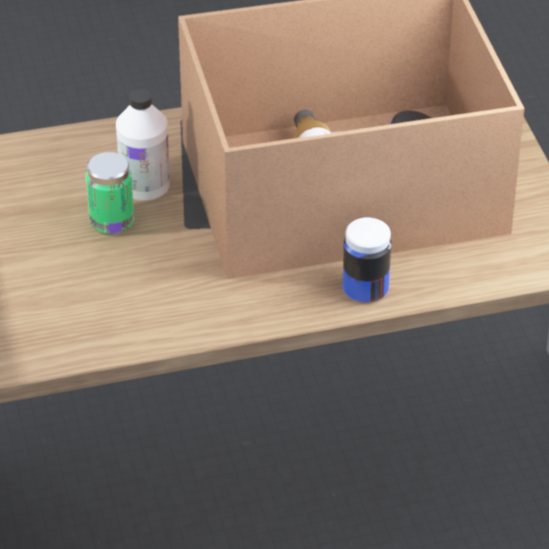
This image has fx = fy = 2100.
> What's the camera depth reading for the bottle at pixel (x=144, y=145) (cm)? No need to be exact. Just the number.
286
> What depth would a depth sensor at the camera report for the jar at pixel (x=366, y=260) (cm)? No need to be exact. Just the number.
273
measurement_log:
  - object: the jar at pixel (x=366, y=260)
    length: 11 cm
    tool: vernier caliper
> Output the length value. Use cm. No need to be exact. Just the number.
11
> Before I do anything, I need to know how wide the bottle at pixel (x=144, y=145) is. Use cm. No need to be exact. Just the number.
7
